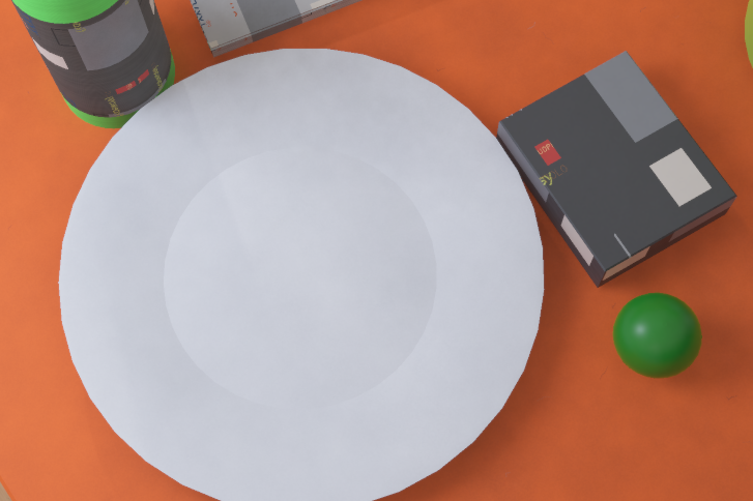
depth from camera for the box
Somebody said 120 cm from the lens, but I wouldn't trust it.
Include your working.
Real size ~ 7.8 cm
Opposite edges: (546, 213), (679, 121)
Apparent size = sqrt((679 - 546)**2 + (213 - 121)**2) = 162 px
Focal length ~ 1380 px
Depth = focal length * real size / apparent size = 1380 * 7.8 / 162 = 66.4 cm
